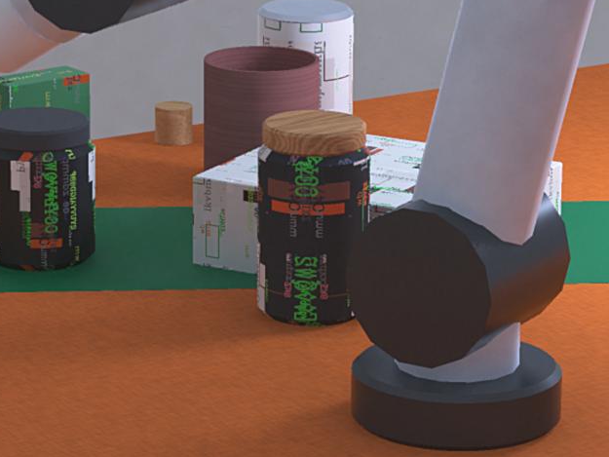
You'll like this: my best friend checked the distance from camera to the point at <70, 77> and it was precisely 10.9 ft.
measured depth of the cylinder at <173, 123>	11.6 ft
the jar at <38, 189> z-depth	10.1 ft
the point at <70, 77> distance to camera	10.9 ft
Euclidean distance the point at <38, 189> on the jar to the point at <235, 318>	0.8 ft
